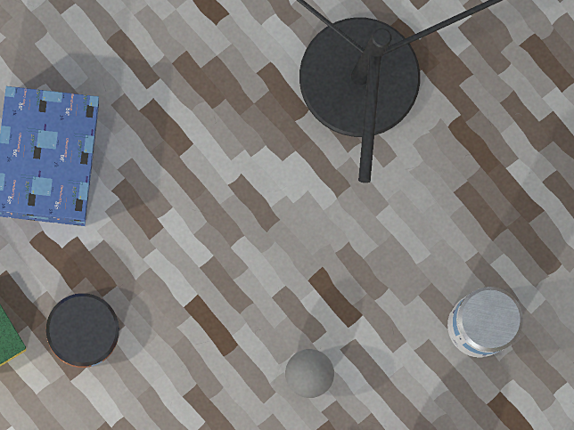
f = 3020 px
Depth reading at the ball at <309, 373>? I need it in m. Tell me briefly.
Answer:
Somewhere near 3.47 metres.
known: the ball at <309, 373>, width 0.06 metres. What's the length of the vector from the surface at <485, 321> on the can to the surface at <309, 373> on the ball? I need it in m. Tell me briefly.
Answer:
Straight line: 0.23 metres.
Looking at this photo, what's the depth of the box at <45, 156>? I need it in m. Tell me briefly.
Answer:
3.79 metres.
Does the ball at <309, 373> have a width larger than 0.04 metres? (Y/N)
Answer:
Y
